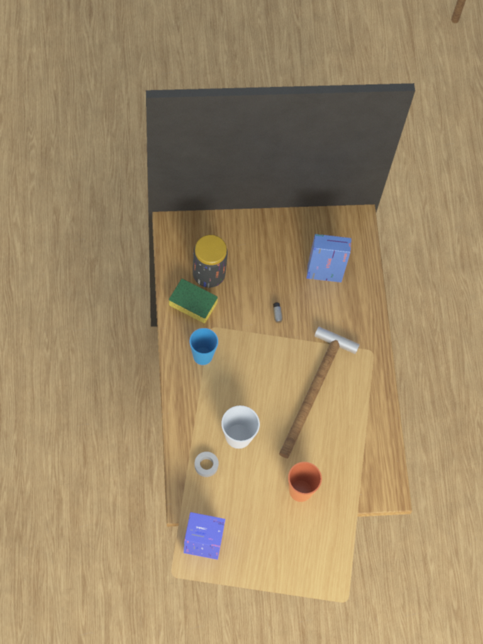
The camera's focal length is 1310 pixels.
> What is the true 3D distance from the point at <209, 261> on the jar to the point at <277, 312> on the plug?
approximately 0.7 feet
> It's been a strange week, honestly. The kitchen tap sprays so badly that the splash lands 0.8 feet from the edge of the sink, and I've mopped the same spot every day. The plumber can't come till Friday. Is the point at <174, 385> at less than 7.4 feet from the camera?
nope
